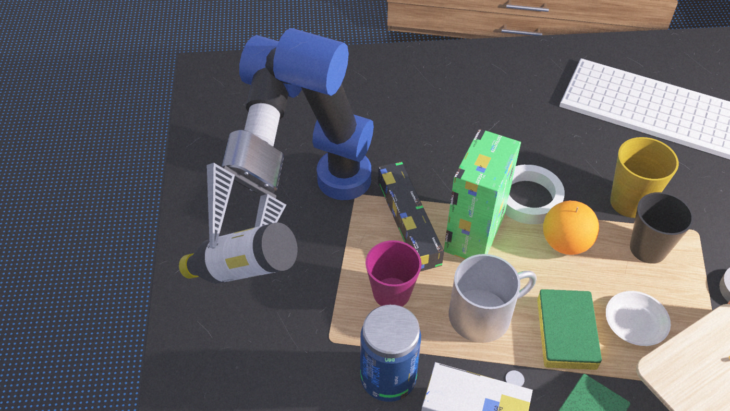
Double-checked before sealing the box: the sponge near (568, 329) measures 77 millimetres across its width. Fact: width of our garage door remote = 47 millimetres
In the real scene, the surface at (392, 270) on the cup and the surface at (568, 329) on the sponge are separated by 259 millimetres, point to point.
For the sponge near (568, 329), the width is 77 millimetres.
